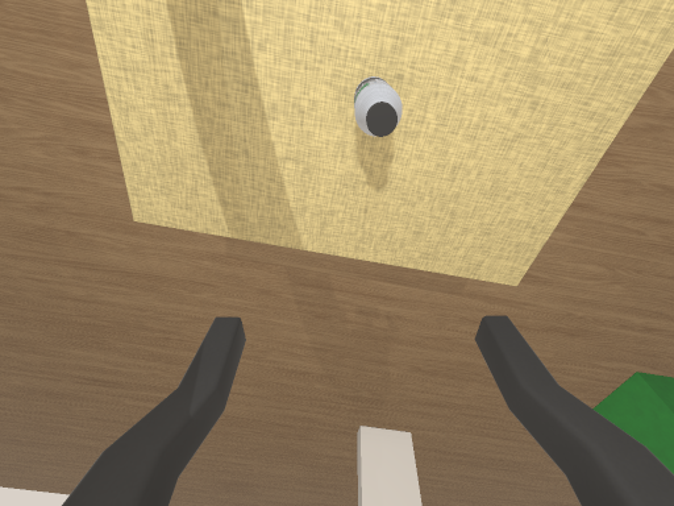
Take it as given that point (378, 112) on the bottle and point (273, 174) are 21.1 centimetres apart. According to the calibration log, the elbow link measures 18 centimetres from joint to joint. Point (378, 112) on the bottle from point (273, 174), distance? The segment joining point (378, 112) on the bottle and point (273, 174) has a length of 21.1 centimetres.
